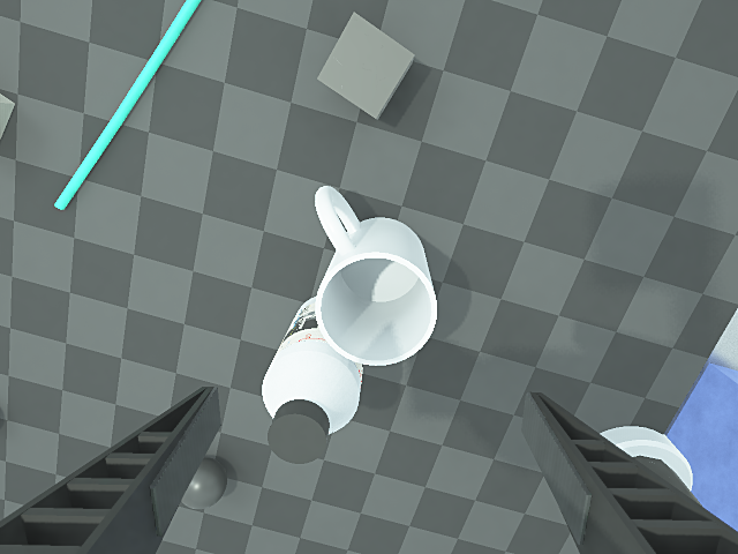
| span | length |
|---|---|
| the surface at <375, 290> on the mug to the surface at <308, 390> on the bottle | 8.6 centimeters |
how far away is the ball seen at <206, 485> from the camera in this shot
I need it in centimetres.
27.6 cm

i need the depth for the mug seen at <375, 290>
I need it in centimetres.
25.5 cm

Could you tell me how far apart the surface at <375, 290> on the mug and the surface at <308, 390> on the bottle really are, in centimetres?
8.6 cm

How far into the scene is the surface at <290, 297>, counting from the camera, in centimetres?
26.2 cm

